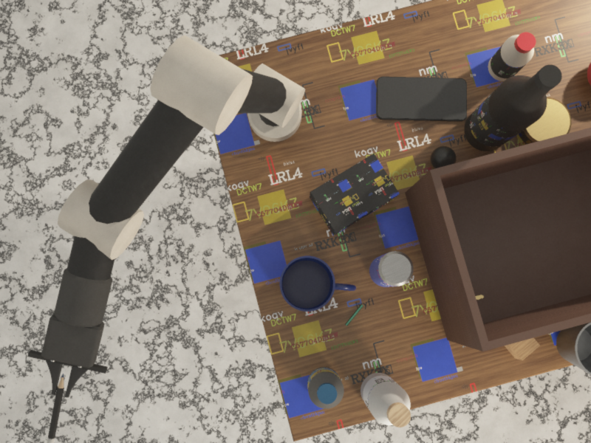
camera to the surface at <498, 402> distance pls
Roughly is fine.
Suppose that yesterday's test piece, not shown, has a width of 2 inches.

70 inches.

